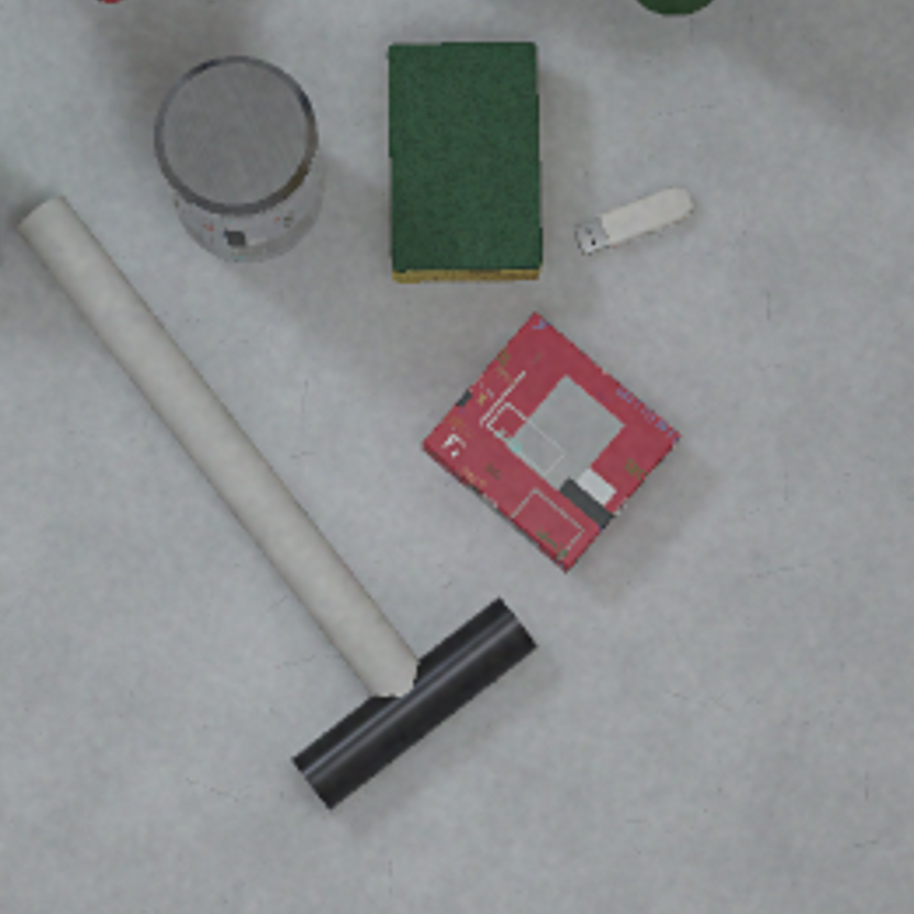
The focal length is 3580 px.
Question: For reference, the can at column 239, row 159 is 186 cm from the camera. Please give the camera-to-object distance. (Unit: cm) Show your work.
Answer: Distance = 186.0 cm (given)
There's nothing to calculate: the depth is 186.0 cm.
